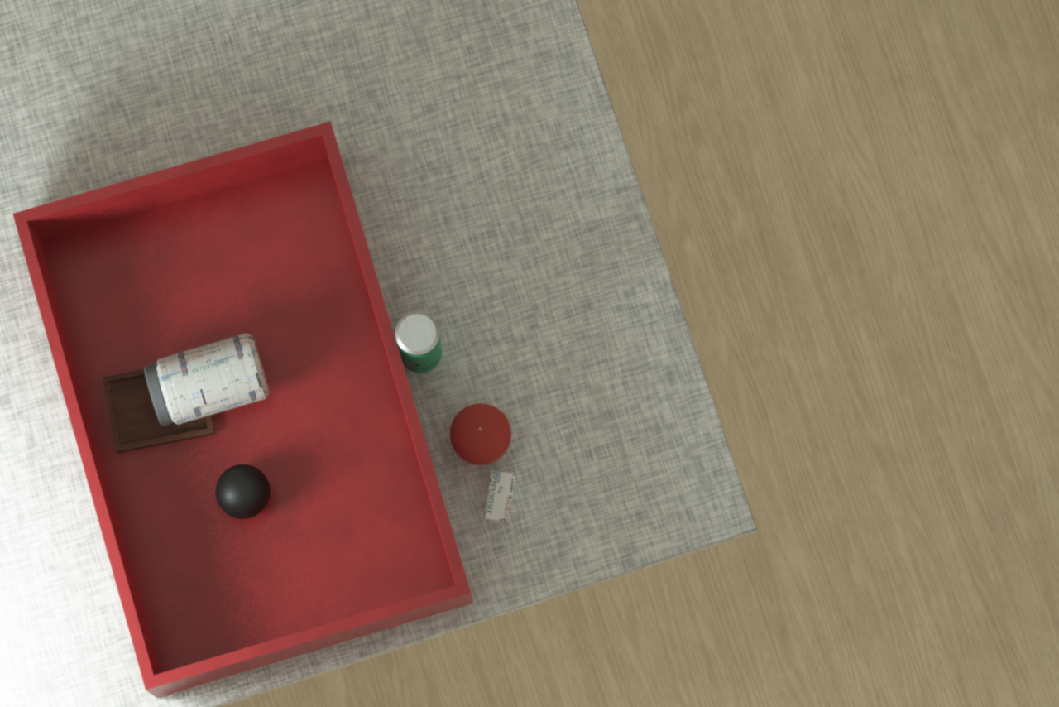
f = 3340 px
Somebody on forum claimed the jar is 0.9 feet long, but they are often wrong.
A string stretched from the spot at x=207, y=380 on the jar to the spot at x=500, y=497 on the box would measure 1.3 feet.
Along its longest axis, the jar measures 0.5 feet.
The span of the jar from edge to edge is 0.3 feet.
